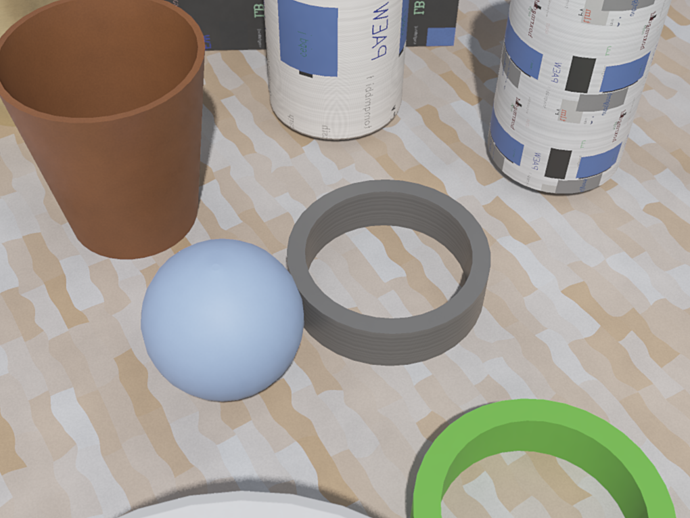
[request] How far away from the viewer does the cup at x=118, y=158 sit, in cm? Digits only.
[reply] 39.1
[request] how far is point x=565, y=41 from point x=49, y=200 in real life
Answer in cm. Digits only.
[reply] 26.4
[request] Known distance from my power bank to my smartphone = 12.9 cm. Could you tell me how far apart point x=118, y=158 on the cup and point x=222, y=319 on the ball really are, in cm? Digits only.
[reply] 8.8
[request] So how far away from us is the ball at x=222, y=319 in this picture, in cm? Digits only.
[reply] 35.7
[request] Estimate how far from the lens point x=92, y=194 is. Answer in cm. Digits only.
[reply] 41.1
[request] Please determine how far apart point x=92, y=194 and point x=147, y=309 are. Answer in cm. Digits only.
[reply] 7
